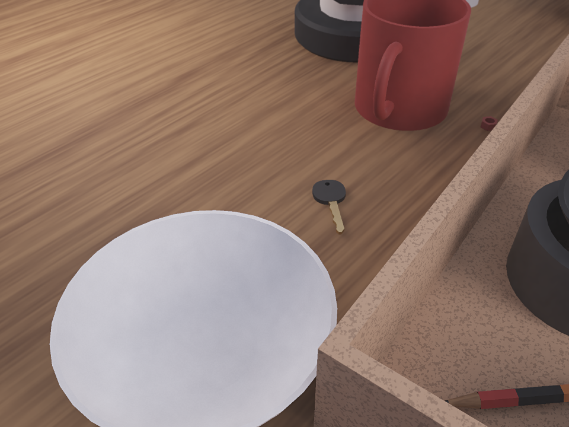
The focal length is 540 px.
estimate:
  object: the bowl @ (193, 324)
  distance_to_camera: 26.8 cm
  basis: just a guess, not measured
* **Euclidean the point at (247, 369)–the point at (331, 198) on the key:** 15.8 cm
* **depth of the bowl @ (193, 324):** 33 cm
